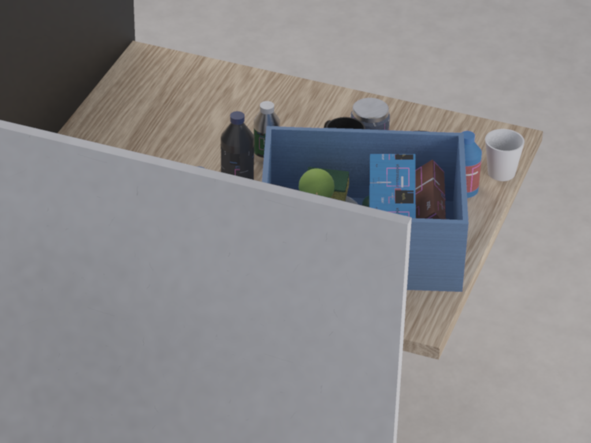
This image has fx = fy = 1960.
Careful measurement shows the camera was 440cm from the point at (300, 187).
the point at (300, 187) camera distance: 440cm
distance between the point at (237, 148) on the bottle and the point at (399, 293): 97cm
